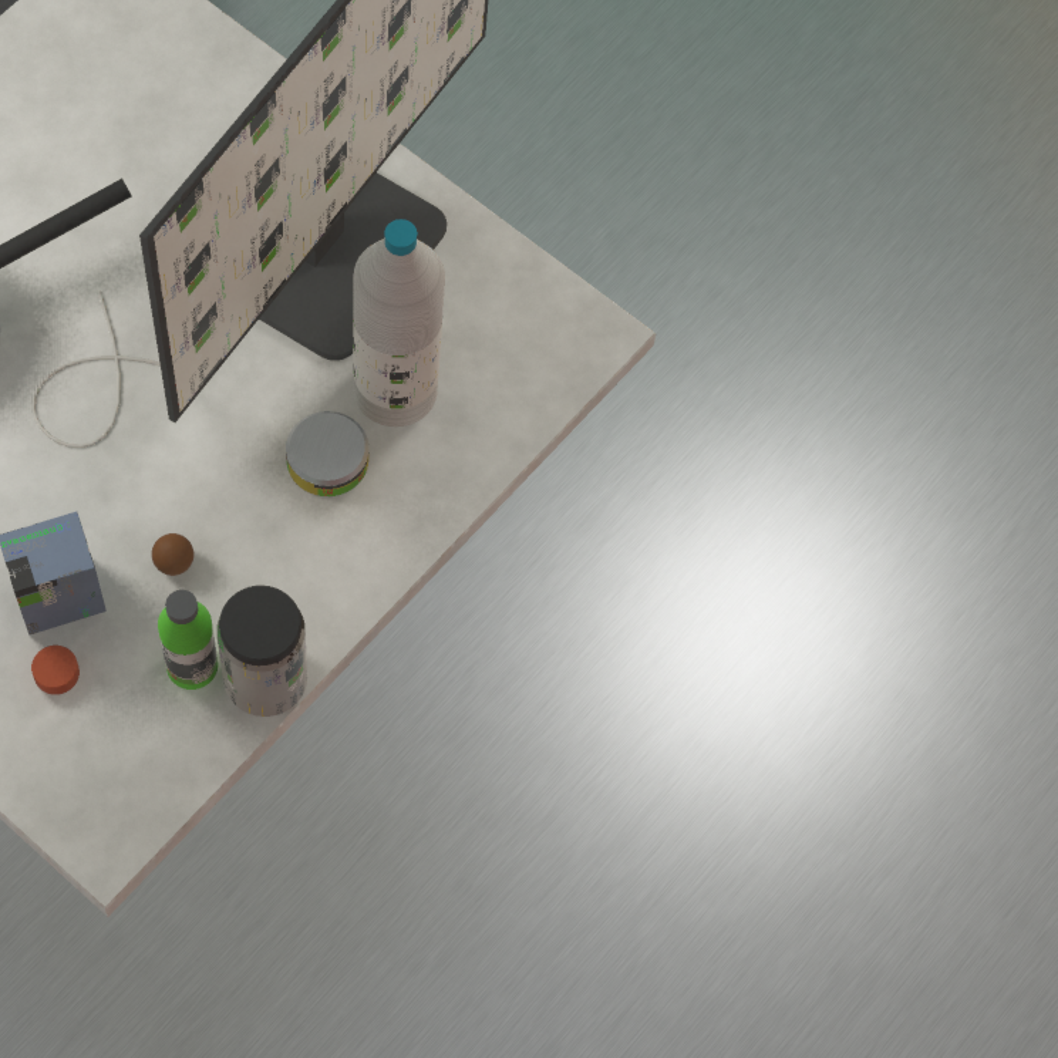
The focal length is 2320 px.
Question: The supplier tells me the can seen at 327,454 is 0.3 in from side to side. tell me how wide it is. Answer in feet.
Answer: That 0.3 in doesn't fit this picture. I'd estimate 0.3 feet.

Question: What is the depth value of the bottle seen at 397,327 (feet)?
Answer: Roughly 7.3 feet

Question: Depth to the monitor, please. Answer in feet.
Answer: Roughly 7.5 feet

